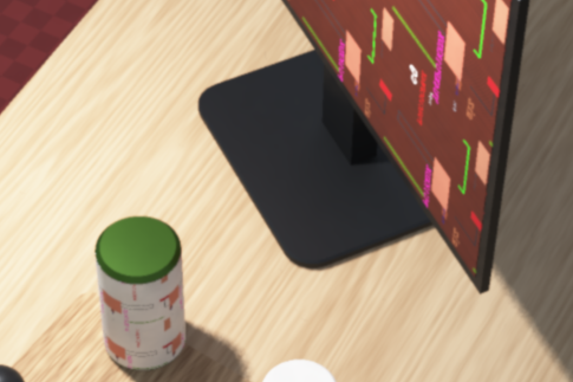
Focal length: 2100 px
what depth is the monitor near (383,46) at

Roughly 5.3ft.

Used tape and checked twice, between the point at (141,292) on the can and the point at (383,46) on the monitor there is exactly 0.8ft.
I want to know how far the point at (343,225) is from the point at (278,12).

Straight line: 0.8ft.

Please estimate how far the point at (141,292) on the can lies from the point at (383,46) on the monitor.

It comes to 0.8ft.

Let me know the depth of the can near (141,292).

It's 4.8ft away.

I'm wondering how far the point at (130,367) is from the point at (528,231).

1.1ft

